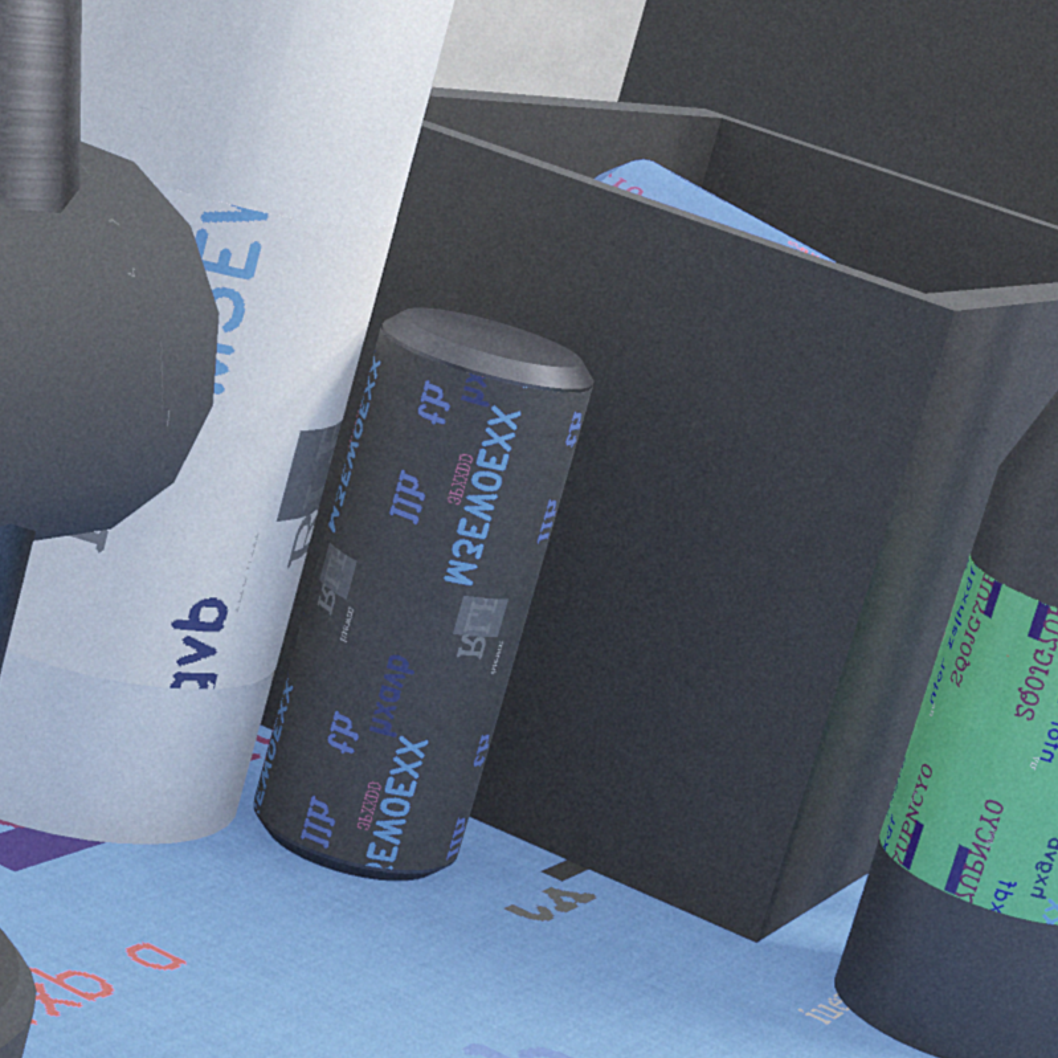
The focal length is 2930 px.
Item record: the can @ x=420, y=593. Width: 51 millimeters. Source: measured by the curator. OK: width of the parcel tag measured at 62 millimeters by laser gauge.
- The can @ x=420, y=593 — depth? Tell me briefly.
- 684 millimeters.
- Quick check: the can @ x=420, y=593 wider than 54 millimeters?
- no
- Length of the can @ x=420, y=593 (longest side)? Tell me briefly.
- 137 millimeters.
